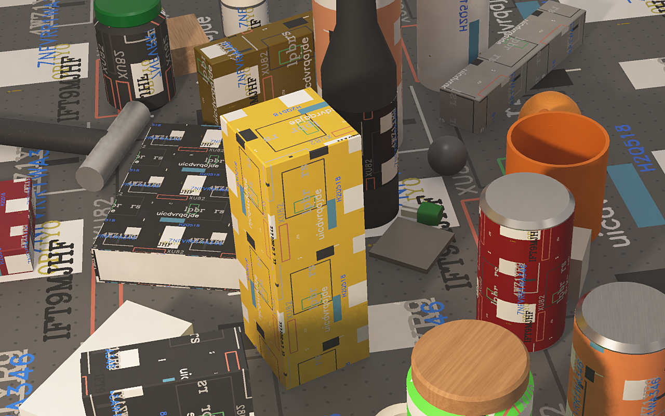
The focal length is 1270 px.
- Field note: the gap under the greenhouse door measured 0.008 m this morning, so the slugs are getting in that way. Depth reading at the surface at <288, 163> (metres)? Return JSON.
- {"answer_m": 0.804}
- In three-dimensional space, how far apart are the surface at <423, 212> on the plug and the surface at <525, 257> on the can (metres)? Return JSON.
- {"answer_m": 0.192}
